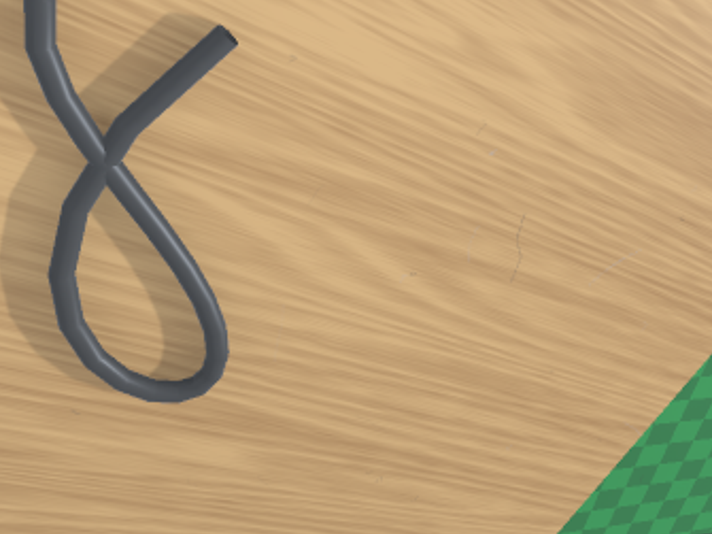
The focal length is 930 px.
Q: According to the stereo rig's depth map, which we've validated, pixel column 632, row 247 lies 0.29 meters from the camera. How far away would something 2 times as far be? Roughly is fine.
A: 0.58 meters
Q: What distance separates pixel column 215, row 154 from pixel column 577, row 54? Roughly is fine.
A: about 0.1 meters
